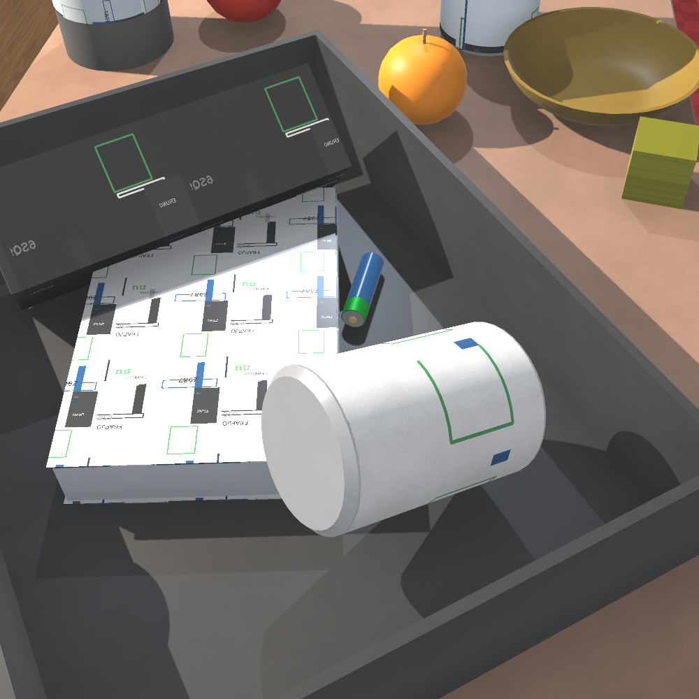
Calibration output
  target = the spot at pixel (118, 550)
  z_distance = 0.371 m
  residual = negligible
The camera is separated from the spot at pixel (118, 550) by 0.371 m.
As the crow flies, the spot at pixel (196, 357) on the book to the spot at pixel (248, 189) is 0.09 m.
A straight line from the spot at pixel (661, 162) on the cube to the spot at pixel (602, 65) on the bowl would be 0.137 m long.
